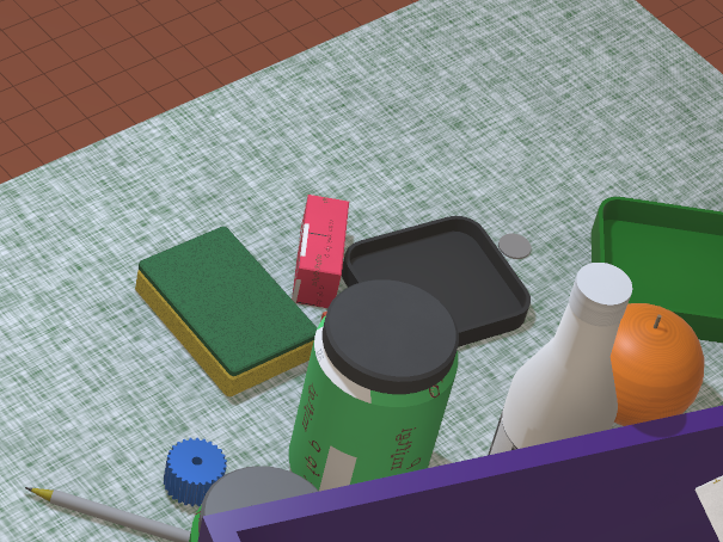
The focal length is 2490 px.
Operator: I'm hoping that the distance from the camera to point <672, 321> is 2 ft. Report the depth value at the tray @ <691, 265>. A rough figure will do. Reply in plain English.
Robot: Maybe 5 ft.
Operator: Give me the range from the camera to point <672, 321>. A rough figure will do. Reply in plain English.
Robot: 5 ft.
